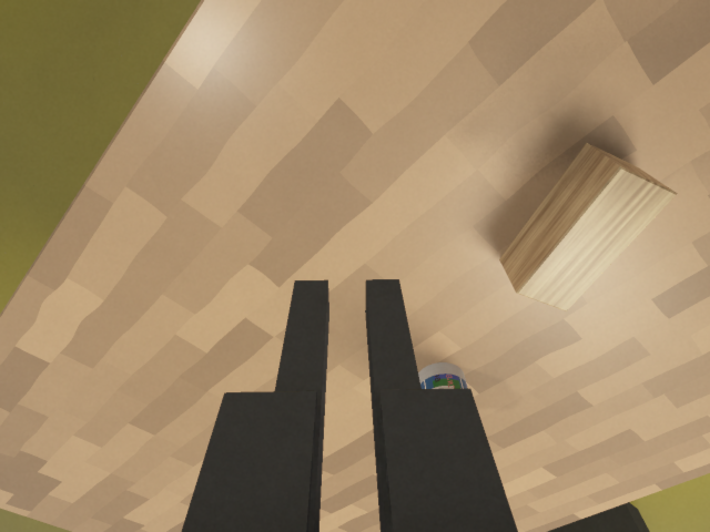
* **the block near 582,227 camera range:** 11 in.
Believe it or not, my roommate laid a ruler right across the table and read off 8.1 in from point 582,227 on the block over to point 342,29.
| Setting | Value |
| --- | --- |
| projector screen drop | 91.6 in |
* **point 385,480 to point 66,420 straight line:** 21.9 in.
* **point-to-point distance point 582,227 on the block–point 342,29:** 8.1 in.
